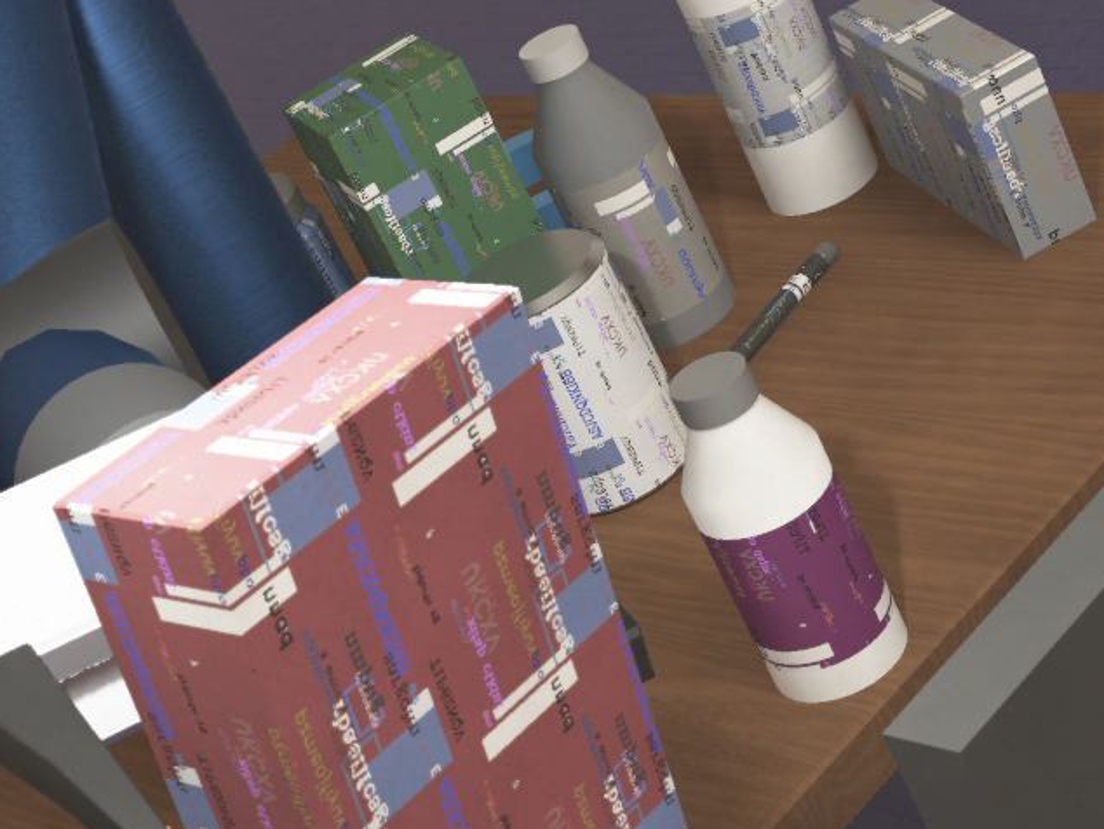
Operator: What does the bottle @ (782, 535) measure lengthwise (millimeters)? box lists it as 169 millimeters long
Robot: 169 millimeters
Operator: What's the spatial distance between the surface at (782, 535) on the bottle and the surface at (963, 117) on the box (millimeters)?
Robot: about 366 millimeters
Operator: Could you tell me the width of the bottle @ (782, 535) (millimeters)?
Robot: about 65 millimeters
